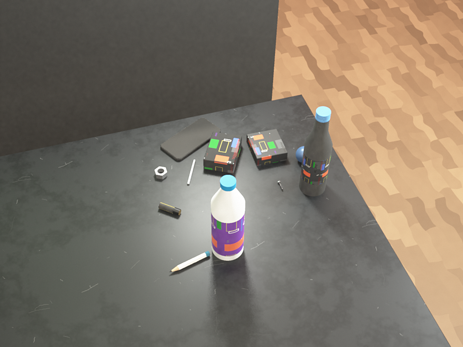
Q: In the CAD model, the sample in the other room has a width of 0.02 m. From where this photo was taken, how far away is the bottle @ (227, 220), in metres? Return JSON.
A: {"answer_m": 1.25}
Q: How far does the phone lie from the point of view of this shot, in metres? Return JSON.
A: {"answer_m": 1.58}
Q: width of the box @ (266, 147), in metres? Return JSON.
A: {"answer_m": 0.08}
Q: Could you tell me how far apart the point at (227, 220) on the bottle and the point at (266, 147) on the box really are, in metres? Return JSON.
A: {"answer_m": 0.34}
